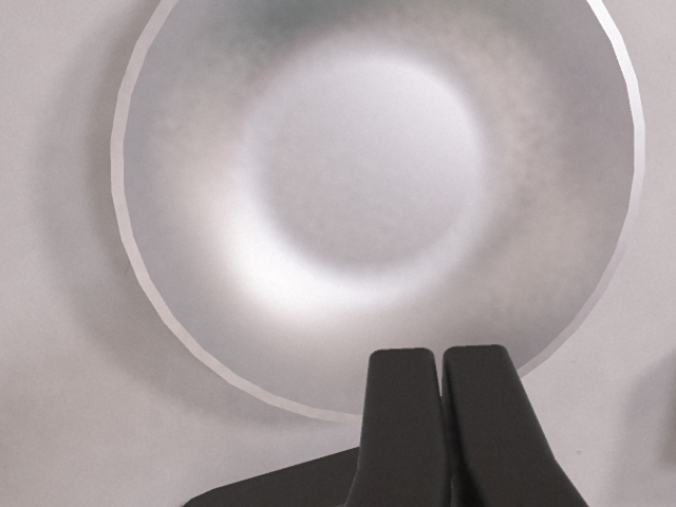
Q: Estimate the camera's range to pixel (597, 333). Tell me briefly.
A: Depth: 0.238 m.
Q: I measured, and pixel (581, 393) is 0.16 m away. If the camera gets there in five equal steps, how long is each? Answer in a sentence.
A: It works out to 0.032 m.
